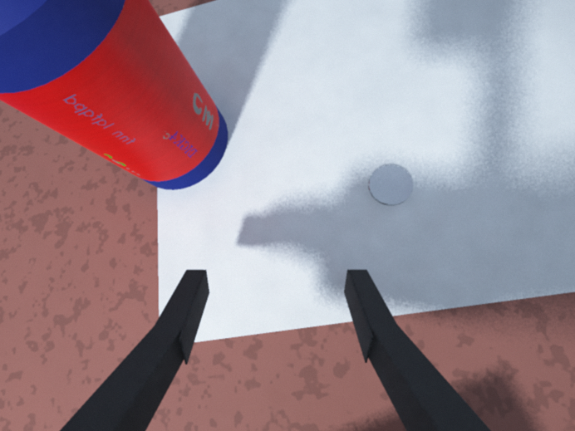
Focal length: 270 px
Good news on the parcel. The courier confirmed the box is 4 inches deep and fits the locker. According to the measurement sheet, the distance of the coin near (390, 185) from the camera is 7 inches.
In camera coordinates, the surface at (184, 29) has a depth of 10 inches.
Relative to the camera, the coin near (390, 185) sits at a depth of 7 inches.
